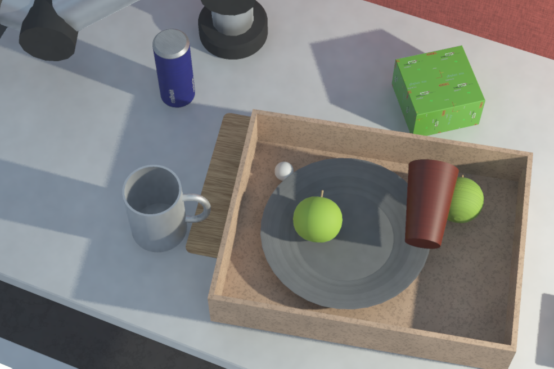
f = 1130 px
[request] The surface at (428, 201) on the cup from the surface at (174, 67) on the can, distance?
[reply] Around 0.41 m, point to point.
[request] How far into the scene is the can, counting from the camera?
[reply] It's about 1.62 m away.
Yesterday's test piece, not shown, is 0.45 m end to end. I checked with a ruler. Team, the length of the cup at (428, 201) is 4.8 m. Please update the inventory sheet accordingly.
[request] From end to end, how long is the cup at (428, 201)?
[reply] That 4.8 m doesn't fit this picture. I'd estimate 0.12 m.
